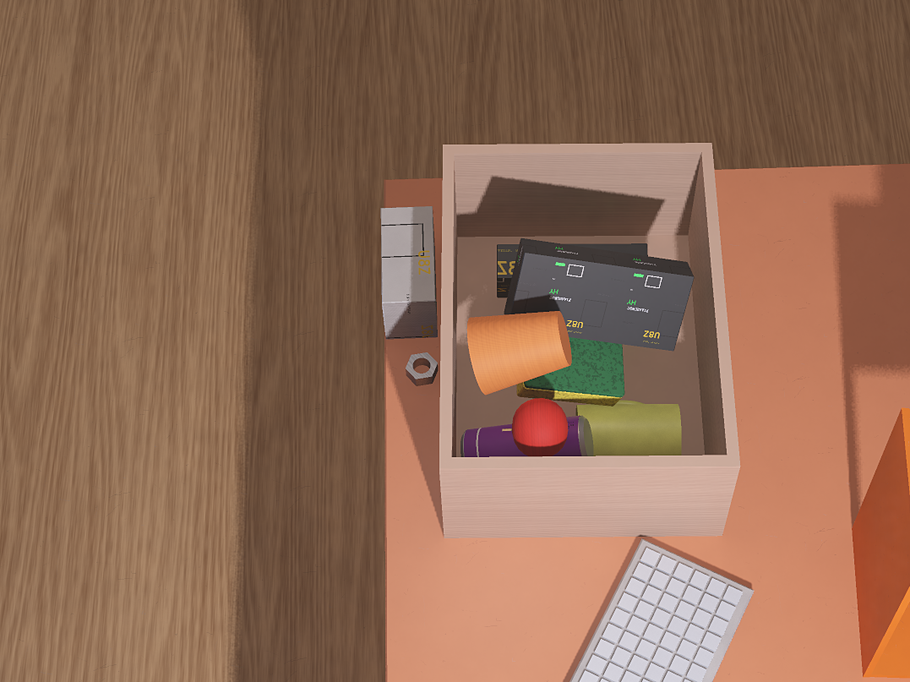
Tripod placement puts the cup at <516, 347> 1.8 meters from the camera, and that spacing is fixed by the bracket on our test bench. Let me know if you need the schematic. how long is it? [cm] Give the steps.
Depth ~ 180.0 cm, as given
Edge pixels: (471, 357), (568, 338)
Span in pixels = sqrt((568 - 471)**2 + (357 - 338)**2) = 99 px
Focal length ~ 1750 px
Physical span = depth * span in pixels / focal length = 180.0 * 99 / 1750 = 10.2 cm
